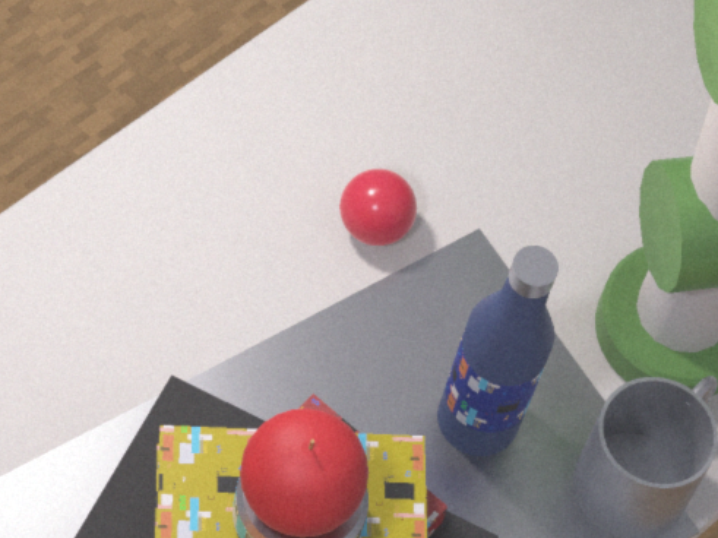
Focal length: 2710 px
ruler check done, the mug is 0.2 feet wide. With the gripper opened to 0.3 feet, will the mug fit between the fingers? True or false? true
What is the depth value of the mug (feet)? approx. 4.6 feet
